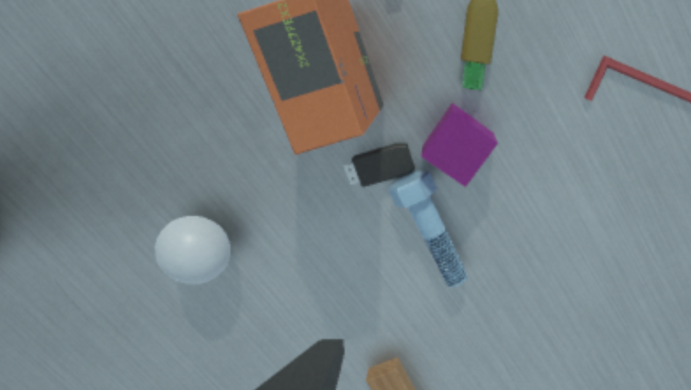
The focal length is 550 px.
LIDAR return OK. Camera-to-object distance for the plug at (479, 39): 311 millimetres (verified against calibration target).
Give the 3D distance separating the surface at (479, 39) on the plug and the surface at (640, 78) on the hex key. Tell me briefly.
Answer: It comes to 100 millimetres.
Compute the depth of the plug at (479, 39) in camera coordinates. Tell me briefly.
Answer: It's 311 millimetres away.
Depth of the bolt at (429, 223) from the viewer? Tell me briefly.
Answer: It's 339 millimetres away.
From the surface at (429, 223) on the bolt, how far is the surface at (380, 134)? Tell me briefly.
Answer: It comes to 64 millimetres.
